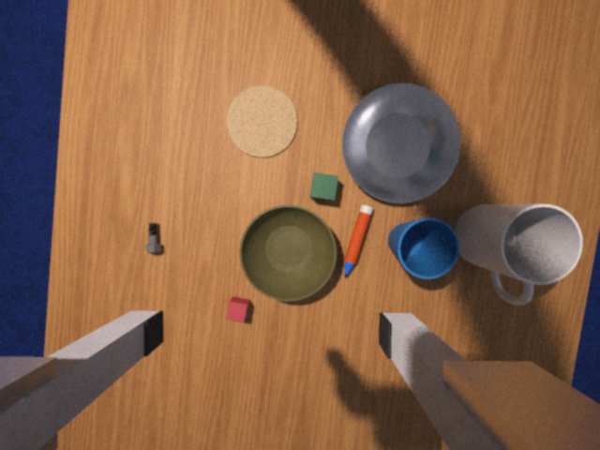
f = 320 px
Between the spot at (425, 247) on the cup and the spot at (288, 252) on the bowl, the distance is 19.5 centimetres.
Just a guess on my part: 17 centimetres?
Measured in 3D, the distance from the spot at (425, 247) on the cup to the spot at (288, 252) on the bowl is 19.5 centimetres.
